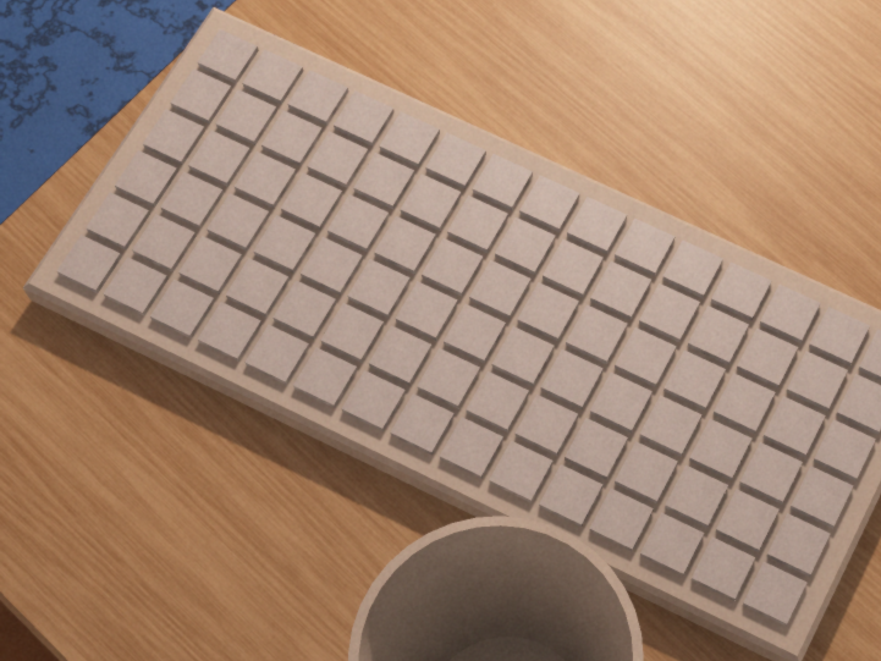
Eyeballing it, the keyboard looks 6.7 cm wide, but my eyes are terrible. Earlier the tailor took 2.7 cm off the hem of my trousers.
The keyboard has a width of 13.1 cm.
